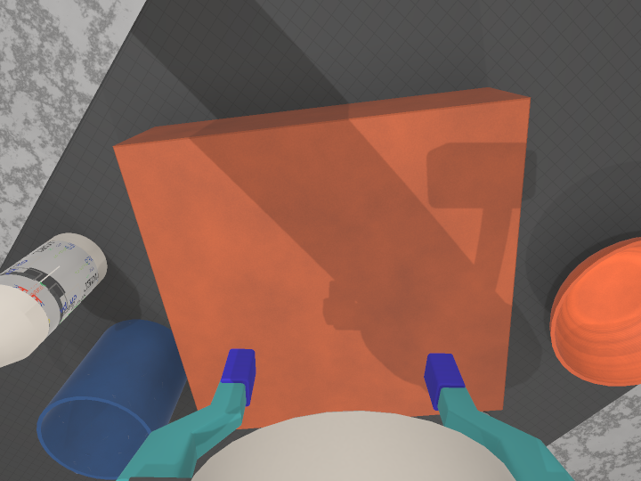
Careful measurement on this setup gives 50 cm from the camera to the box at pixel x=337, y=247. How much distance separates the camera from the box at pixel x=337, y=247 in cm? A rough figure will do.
50
